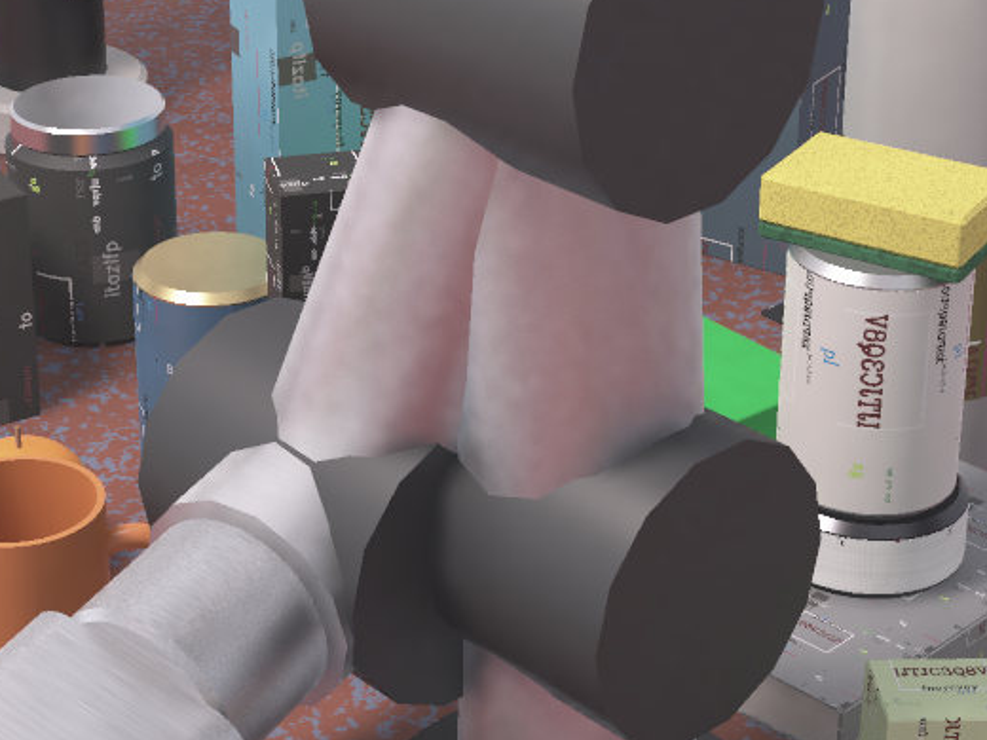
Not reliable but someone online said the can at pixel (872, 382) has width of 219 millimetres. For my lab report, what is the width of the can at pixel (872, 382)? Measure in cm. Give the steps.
Depth ≈ 103.4 cm
Edge pixels: (780, 377), (963, 393)
Span in pixels = √((963 - 780)² + (393 - 377)²) = 184 px
Focal length ≈ 2560 px
Real span = depth · span in pixels / focal length = 103.4 · 184 / 2560 = 7.4 cm
